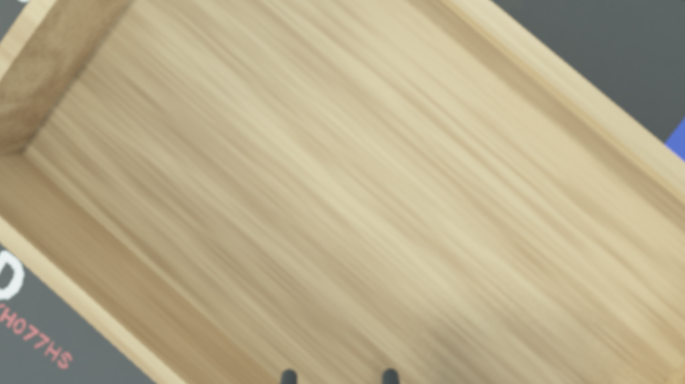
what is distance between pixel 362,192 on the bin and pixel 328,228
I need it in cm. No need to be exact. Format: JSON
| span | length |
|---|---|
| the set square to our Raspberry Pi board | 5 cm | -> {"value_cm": 2}
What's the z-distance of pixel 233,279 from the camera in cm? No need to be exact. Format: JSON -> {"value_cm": 32}
